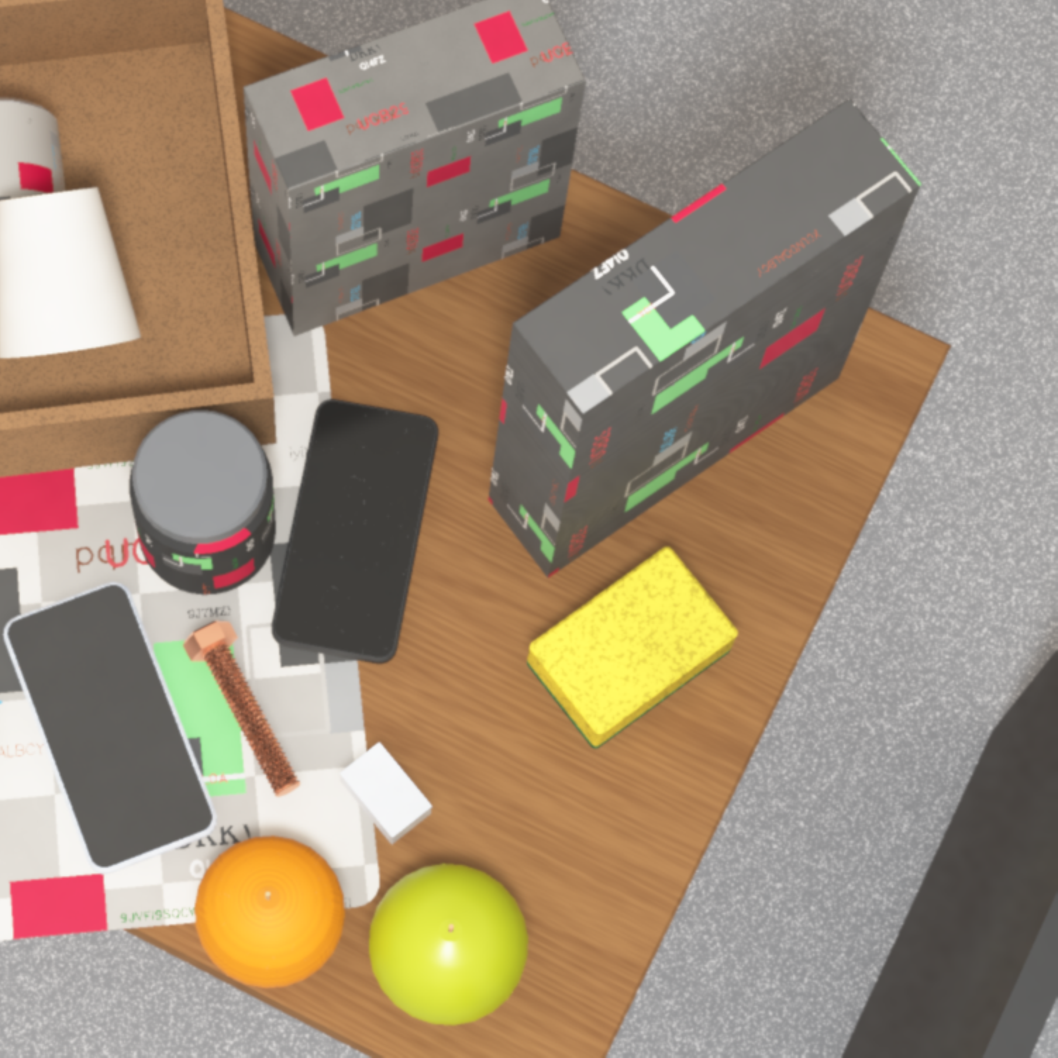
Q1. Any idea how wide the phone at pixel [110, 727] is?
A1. 0.07 metres

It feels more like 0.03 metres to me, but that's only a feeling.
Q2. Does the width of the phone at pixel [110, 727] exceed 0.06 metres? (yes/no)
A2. Yes

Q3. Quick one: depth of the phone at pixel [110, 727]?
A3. 1.71 metres

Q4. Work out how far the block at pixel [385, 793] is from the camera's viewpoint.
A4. 1.68 metres

